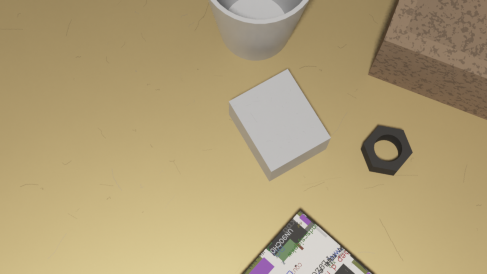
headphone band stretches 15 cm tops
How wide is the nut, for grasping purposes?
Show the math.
Distance ≈ 64.6 cm
Edge pixels: (369, 170), (403, 129)
Size in pixels = √((403 − 369)² + (170 − 129)²) = 53 px
Focal length ≈ 870 px
Real size = distance × size in pixels / focal length = 64.6 × 53 / 870 = 3.9 cm
